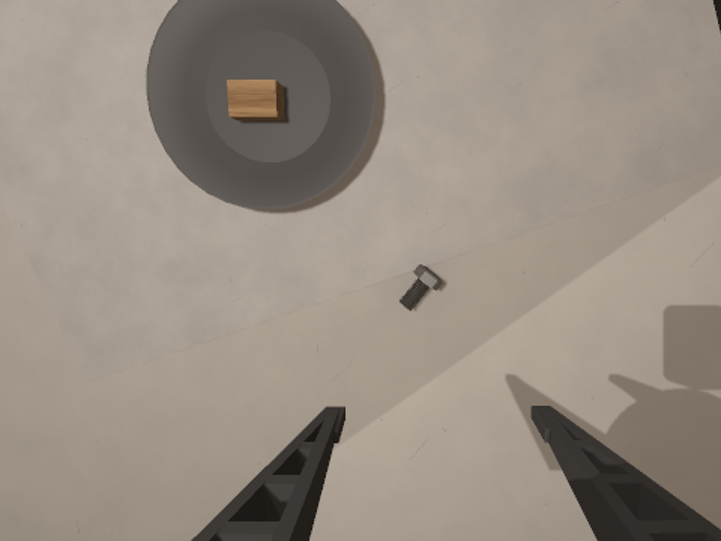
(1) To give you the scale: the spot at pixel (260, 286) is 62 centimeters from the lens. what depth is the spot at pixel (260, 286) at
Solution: 62 centimeters
